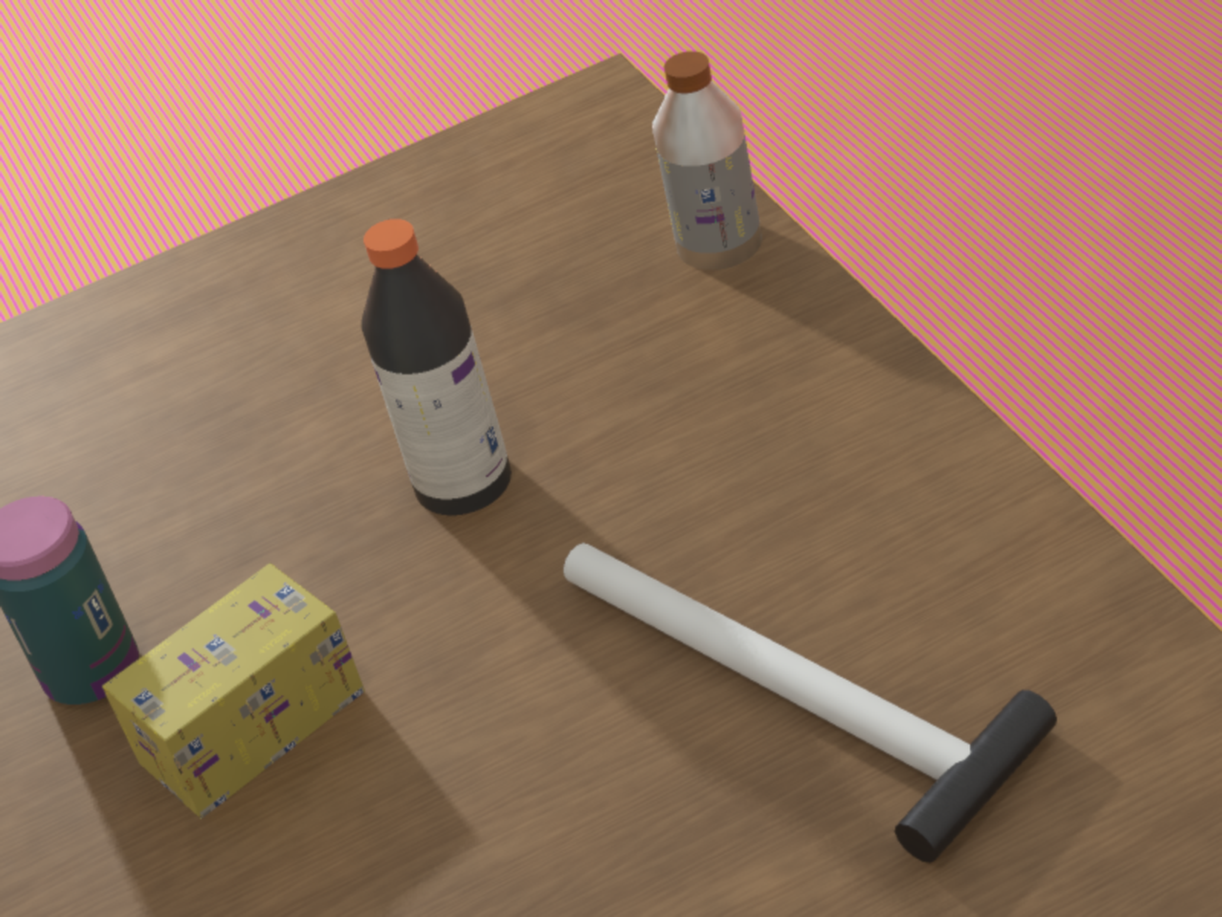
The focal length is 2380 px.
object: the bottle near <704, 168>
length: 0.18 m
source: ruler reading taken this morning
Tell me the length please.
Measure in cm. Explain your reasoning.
True size ≈ 18.0 cm (your figure)
So the length is 18.0 cm.
